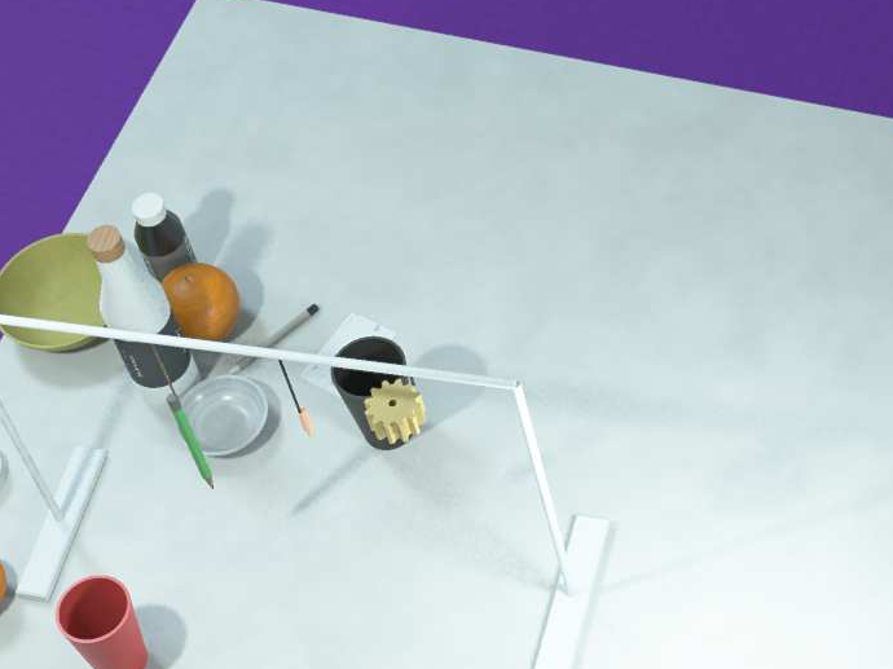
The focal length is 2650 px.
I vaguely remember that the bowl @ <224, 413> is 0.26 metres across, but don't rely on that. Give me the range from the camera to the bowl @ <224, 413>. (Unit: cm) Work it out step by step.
Actual size ~ 7.4 cm
Edge pixels: (193, 429), (263, 394)
Size in pixels = sqrt((263 - 193)**2 + (429 - 394)**2) = 78 px
Depth = focal length * actual size / size in pixels = 2650 * 7.4 / 78 = 251.4 cm
